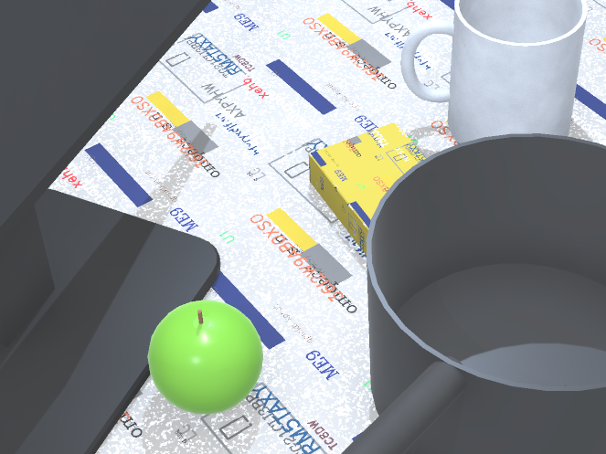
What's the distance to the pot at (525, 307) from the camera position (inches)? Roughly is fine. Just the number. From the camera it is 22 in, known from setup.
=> 22
